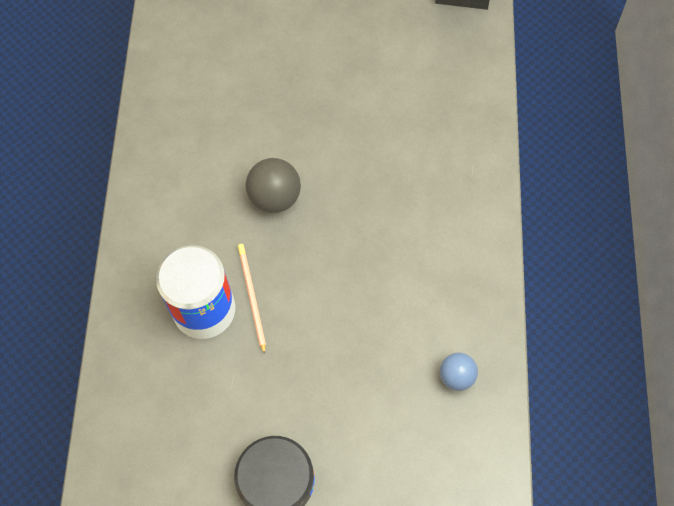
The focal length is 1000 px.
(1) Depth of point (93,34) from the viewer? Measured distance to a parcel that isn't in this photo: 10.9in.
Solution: The depth of point (93,34) is 81.8in.
